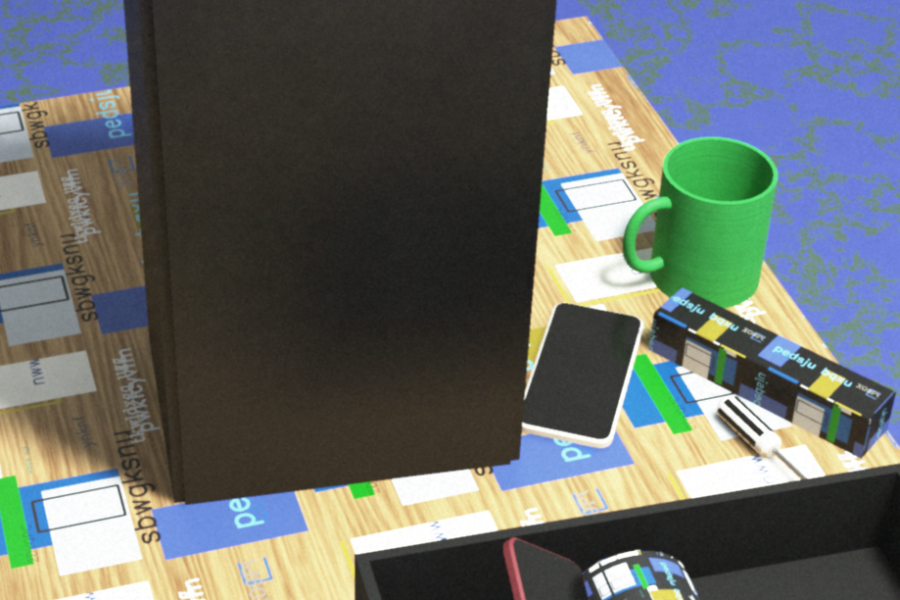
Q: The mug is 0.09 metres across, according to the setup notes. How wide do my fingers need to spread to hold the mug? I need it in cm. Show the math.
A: Physical span = 9.0 cm (your figure)
So the width is 9.0 cm.
